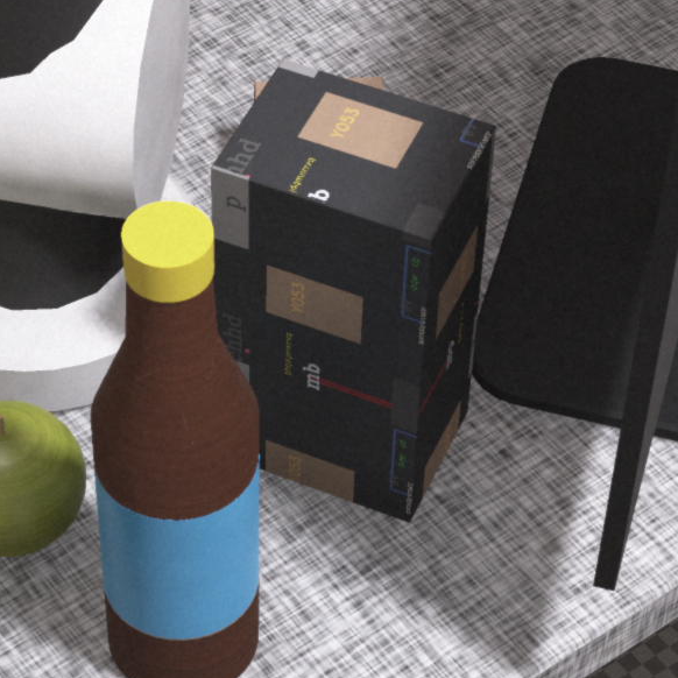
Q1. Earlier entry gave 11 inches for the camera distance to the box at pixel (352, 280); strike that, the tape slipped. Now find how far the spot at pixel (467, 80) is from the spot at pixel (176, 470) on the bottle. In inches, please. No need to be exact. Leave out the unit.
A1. 16

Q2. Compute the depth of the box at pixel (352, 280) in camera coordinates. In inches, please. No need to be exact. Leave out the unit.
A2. 37

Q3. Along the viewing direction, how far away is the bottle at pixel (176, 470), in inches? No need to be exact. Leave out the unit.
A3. 34

